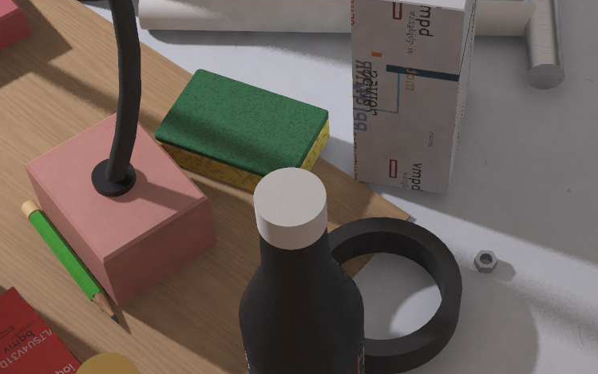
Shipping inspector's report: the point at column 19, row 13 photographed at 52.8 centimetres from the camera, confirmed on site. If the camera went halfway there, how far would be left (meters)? 0.264 m
